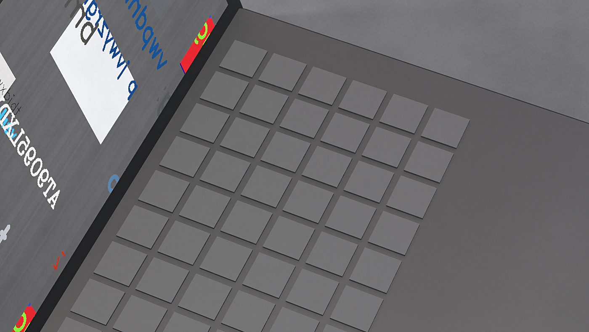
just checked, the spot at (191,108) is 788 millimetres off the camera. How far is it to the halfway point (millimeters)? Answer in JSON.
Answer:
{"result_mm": 394}
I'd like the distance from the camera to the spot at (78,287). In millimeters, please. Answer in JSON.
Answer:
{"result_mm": 729}
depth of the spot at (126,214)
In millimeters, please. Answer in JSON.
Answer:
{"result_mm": 752}
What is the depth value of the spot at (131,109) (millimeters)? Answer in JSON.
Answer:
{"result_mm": 750}
